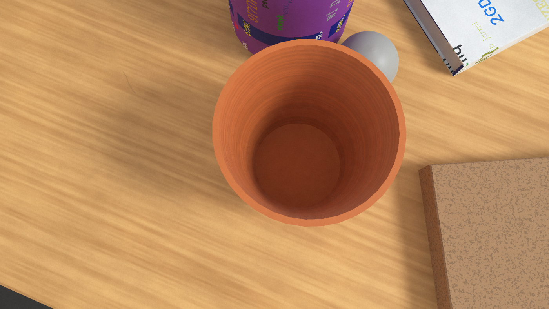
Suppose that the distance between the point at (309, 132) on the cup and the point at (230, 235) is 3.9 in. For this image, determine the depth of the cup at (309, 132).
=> About 13.2 in.
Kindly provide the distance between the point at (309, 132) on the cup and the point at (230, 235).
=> 3.9 in.
